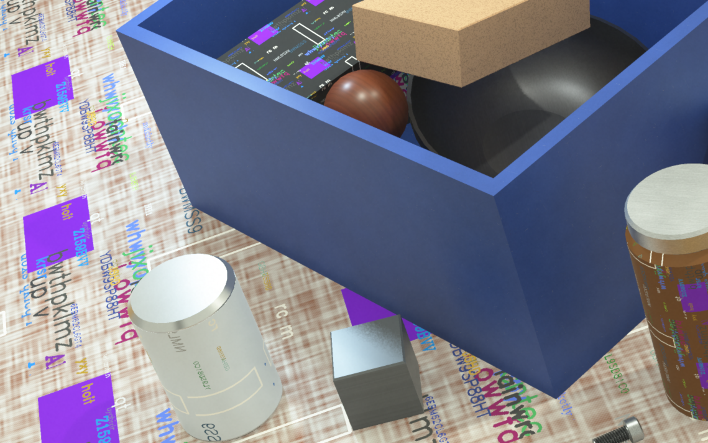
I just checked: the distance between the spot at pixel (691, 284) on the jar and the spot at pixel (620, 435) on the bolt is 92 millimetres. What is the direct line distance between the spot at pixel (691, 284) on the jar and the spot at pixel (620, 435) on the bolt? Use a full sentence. As the crow flies, the spot at pixel (691, 284) on the jar to the spot at pixel (620, 435) on the bolt is 92 millimetres.
